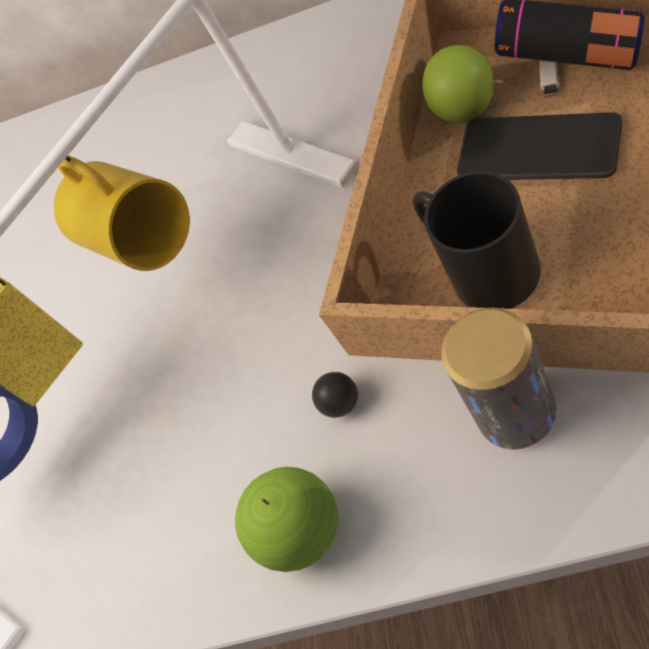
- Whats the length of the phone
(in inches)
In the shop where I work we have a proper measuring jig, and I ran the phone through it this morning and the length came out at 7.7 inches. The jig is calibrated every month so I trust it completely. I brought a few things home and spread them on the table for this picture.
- 7.7 inches
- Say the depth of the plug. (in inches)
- Approximately 47.7 inches
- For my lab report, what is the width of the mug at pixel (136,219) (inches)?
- Approximately 3.9 inches
